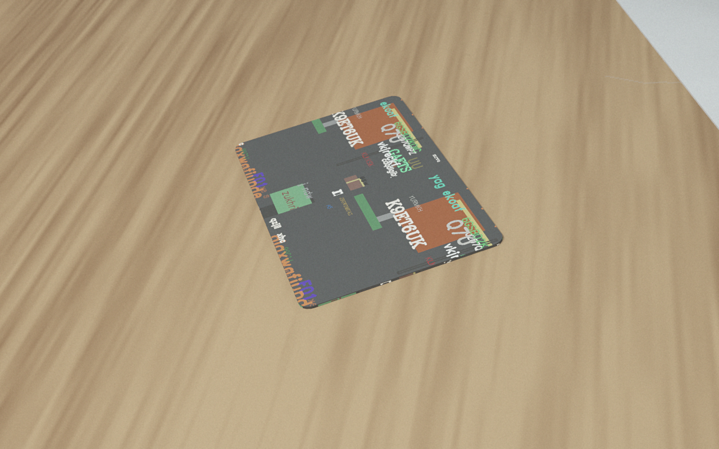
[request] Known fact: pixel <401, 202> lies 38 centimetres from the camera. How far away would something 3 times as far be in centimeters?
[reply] 114
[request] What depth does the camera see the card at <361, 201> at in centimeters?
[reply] 38.5
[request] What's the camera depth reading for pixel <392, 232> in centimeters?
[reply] 36.7
